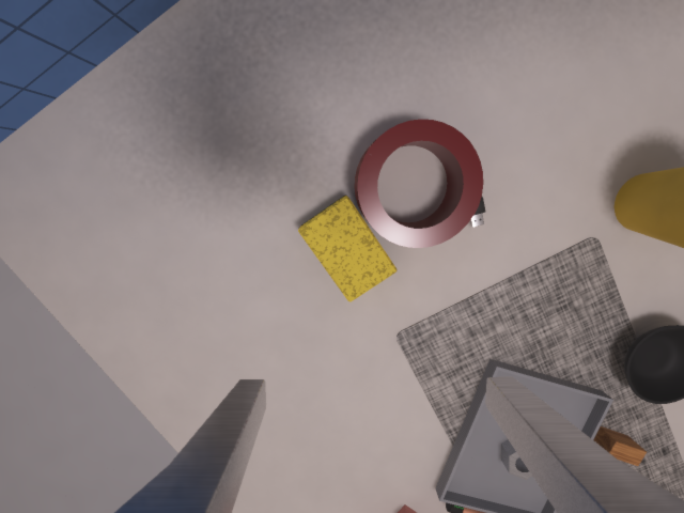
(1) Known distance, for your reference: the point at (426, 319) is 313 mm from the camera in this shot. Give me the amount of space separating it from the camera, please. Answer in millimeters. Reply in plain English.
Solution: Measured from the camera, the point at (426, 319) is 313 mm away.
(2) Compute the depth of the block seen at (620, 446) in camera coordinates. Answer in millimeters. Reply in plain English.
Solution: Seen from the camera, the block seen at (620, 446) lies at a depth of 318 mm.
